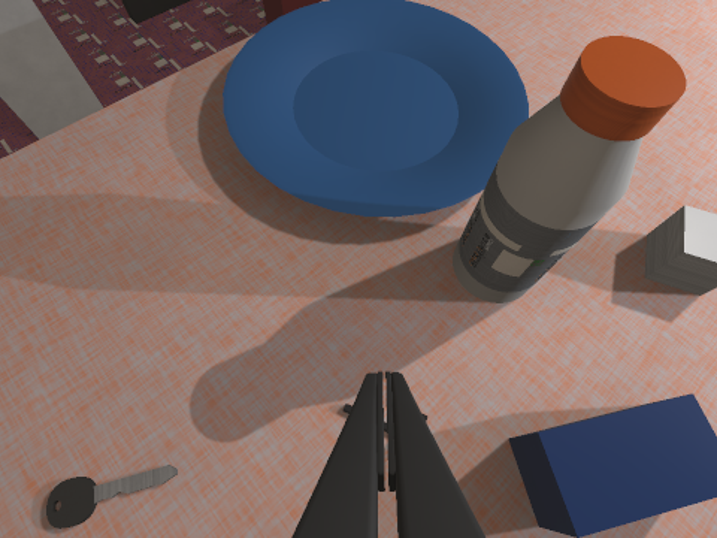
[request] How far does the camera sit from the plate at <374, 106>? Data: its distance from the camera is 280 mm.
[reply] 280 mm
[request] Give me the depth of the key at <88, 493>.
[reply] around 177 mm
